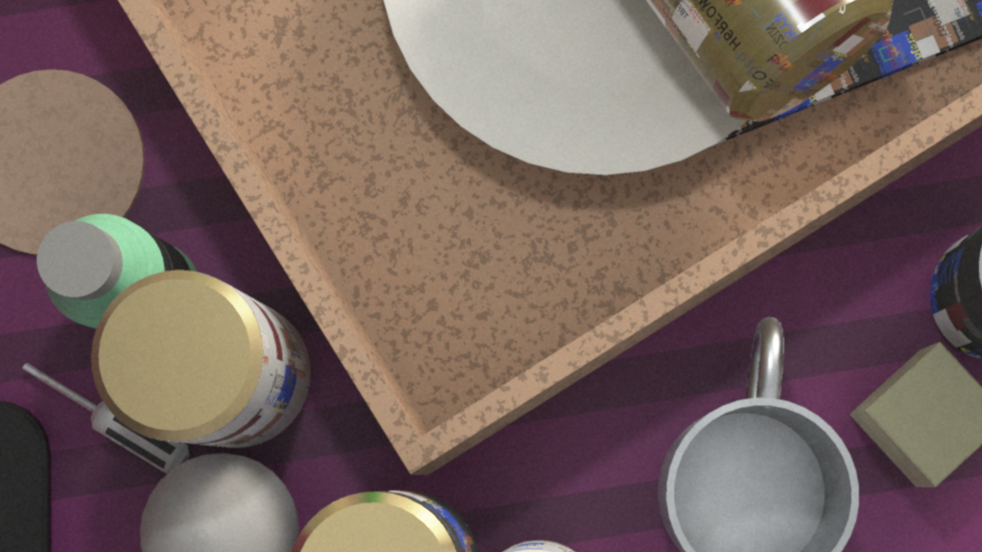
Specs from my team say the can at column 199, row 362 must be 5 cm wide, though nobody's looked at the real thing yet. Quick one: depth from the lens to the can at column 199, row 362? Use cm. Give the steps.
True size: about 6.4 cm
Edge pixels: (192, 443), (210, 276)
Size in pixels = sqrt((210 - 192)^2 + (443 - 276)^2) = 168 px
Focal length: about 1680 px
Distance from the camera = focal length * true size / size in pixels = 1680 * 6.4 / 168 = 64.0 cm
